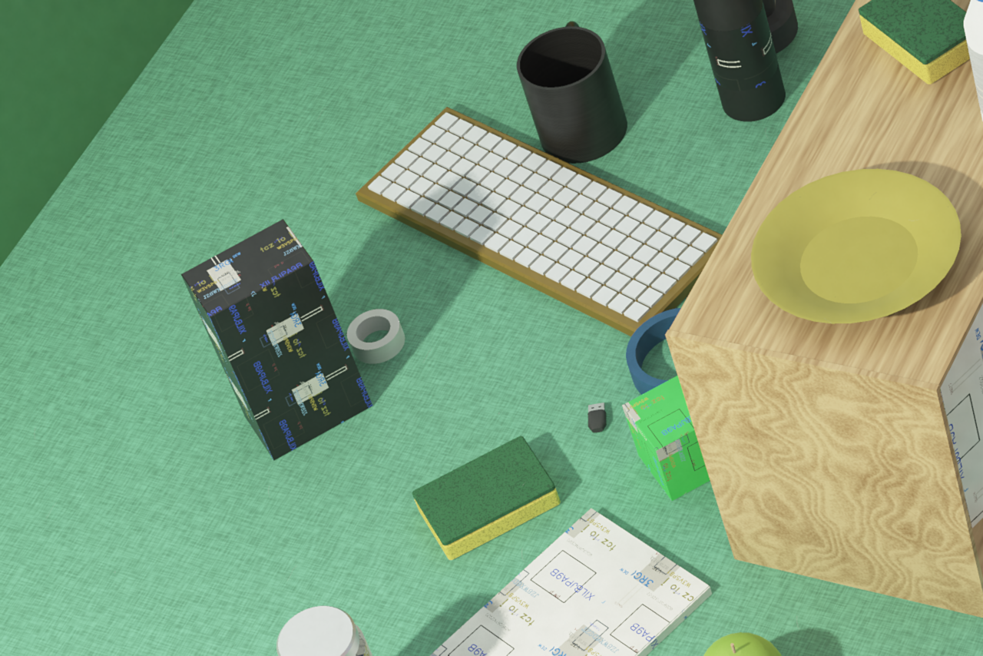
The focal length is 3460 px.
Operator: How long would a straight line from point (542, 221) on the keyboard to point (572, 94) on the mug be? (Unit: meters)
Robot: I'd say 0.12 metres.
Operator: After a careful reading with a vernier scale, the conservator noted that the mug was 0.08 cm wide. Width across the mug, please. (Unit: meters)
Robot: Roughly 0.08 metres. The 0.08 cm figure must have the wrong number or unit.
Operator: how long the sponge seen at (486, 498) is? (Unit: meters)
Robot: close to 0.11 metres
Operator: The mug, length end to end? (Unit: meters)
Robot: Roughly 0.13 metres.
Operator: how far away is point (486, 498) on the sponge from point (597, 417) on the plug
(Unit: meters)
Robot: Approximately 0.13 metres.
